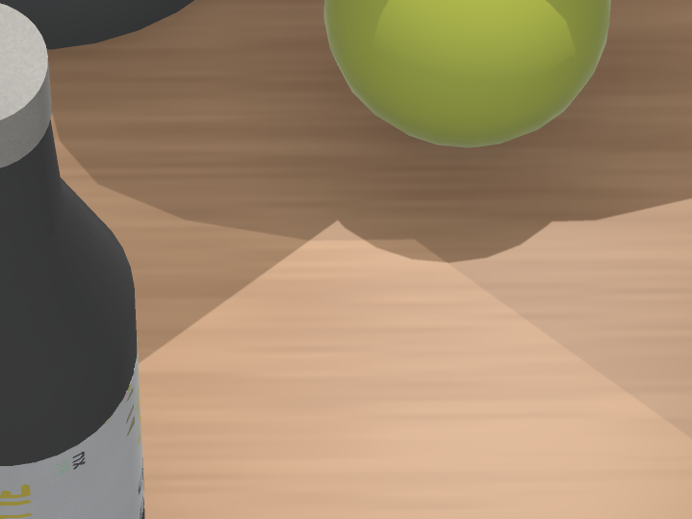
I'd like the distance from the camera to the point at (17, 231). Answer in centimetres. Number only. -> 70.4
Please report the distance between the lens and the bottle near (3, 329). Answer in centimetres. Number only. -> 72.3
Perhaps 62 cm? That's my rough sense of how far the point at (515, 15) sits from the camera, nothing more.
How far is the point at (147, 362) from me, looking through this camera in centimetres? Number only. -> 90.4
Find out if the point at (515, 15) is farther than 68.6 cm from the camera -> Yes
